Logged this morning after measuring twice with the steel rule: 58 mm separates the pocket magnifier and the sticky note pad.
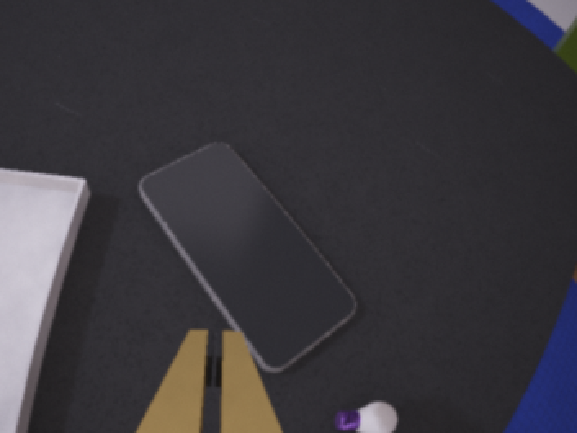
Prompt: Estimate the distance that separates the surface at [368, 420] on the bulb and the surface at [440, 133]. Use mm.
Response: Somewhere around 281 mm.

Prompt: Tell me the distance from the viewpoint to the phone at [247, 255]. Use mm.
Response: That's 252 mm.

